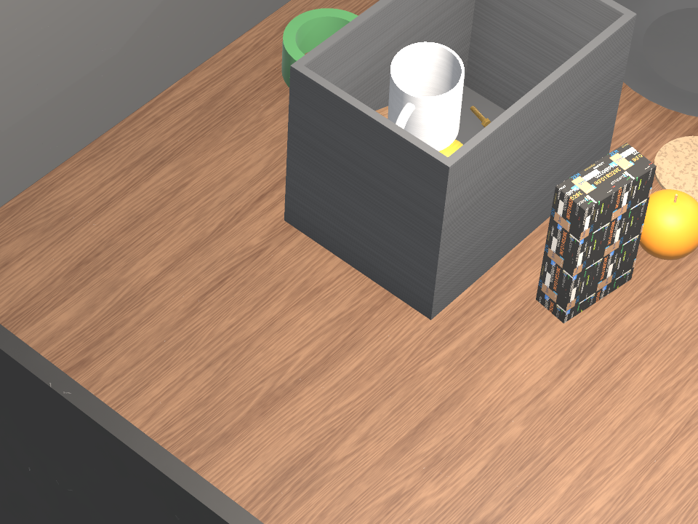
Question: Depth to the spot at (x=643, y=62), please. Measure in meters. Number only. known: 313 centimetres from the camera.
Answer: 3.13

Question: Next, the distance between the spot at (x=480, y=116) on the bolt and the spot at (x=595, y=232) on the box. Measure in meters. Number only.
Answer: 0.4

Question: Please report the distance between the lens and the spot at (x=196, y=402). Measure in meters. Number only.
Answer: 2.68

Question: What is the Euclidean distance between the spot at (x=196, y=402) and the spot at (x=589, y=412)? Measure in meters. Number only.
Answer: 0.49

